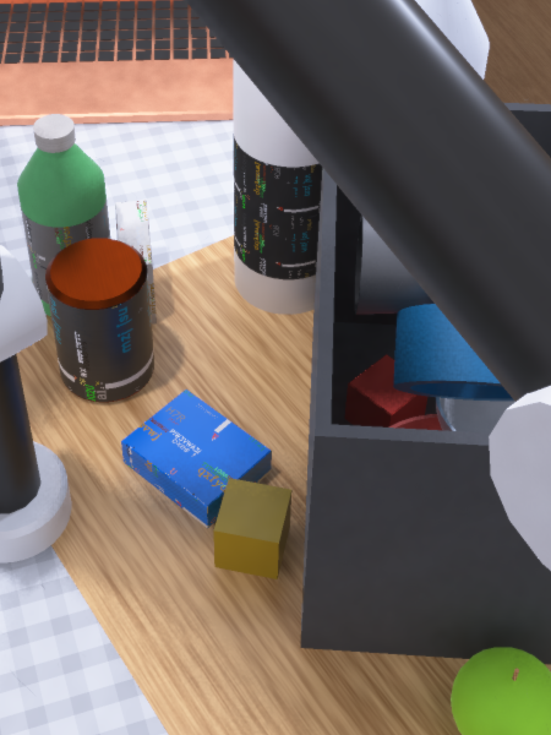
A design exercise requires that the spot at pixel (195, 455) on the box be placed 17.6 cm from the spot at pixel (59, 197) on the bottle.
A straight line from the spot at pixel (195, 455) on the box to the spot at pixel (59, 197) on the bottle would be 21.7 cm long.
